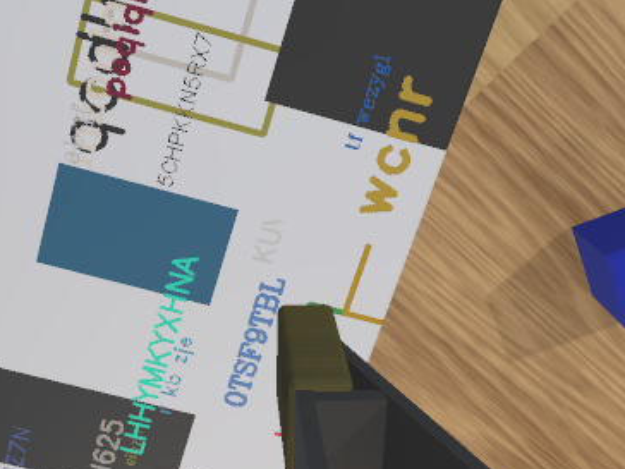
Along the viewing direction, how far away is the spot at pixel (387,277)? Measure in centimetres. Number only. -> 18.4
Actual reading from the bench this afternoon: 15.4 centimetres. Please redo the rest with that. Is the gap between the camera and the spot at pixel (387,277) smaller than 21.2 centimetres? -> yes
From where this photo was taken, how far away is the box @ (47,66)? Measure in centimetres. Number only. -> 13.3
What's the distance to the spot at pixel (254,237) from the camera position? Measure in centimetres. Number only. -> 14.8
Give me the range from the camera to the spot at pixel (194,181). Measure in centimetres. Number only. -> 14.3
